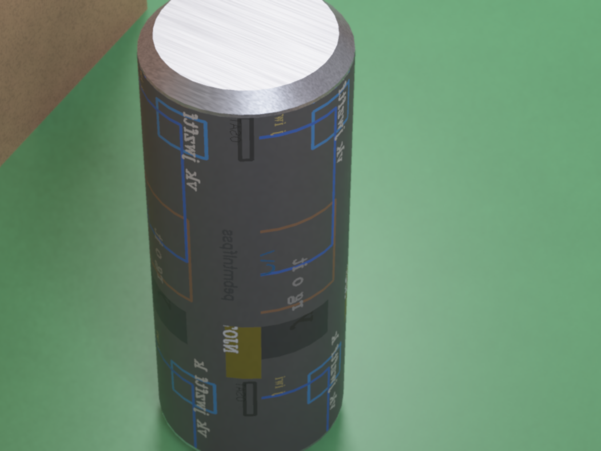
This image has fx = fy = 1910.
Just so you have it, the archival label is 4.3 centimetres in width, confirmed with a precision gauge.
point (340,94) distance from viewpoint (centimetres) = 45.7
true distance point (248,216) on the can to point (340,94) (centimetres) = 3.8
